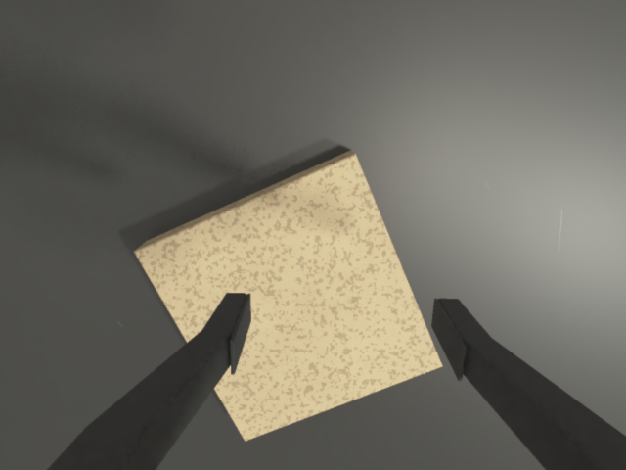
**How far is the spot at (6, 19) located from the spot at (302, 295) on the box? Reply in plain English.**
A straight line from the spot at (302, 295) on the box to the spot at (6, 19) would be 22.1 centimetres long.

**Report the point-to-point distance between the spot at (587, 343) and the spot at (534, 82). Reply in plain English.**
Going straight from the spot at (587, 343) to the spot at (534, 82) covers 17.5 centimetres.

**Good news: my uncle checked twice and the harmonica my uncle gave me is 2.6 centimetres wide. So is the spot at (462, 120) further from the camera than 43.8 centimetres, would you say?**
nope

